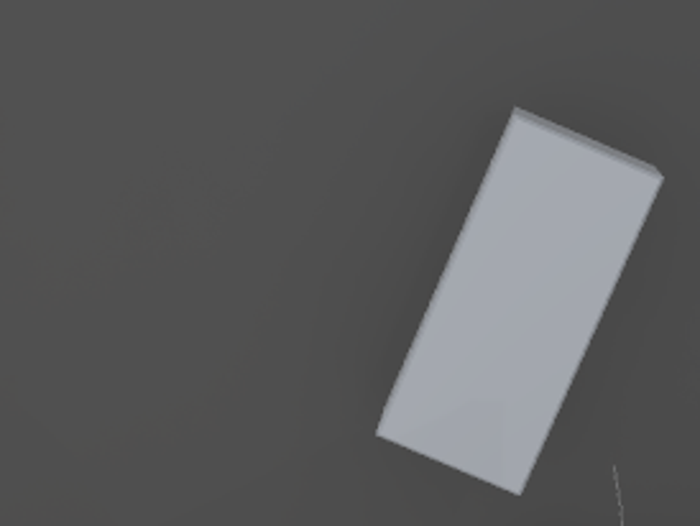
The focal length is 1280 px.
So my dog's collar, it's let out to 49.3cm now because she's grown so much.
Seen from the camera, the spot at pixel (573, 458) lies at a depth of 25cm.
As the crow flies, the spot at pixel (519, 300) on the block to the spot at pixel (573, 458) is 4.1cm.
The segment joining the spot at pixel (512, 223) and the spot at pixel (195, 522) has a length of 9cm.
